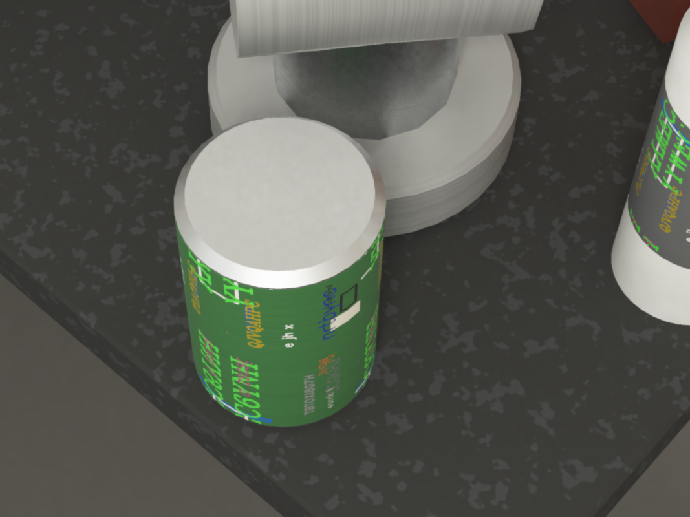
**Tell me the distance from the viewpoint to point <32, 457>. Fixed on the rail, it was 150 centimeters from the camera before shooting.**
The distance from the camera to point <32, 457> is 150 centimeters.

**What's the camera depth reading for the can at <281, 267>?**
The can at <281, 267> has a depth from the camera of 48.7 centimeters.

